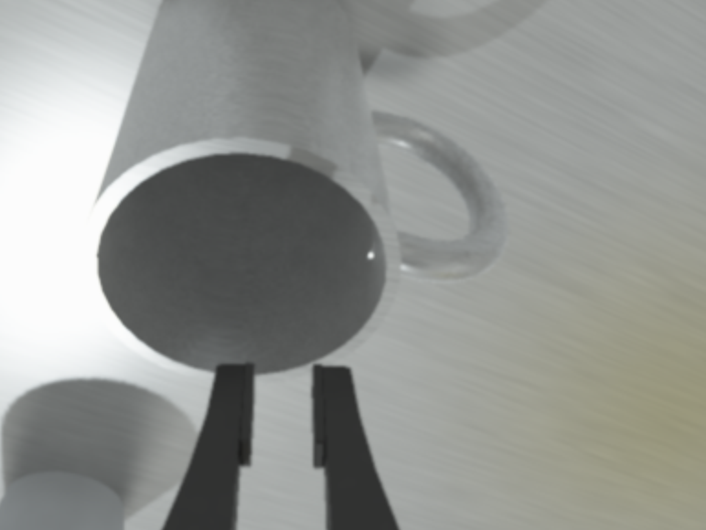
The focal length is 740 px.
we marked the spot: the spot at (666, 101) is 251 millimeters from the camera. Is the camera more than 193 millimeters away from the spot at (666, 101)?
Yep.
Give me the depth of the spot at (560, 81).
That's 243 millimeters.
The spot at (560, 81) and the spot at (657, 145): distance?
Straight line: 45 millimeters.
